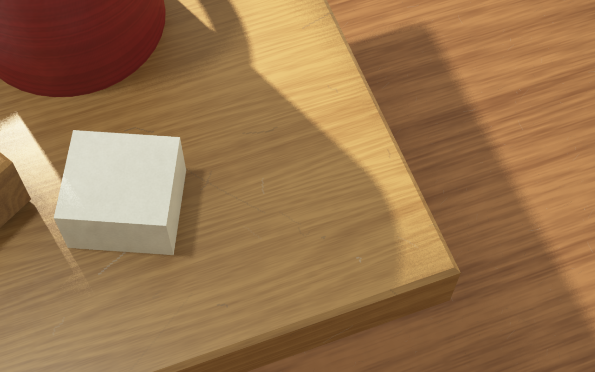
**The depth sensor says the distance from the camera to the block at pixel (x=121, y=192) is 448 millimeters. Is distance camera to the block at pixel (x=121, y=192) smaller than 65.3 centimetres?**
yes

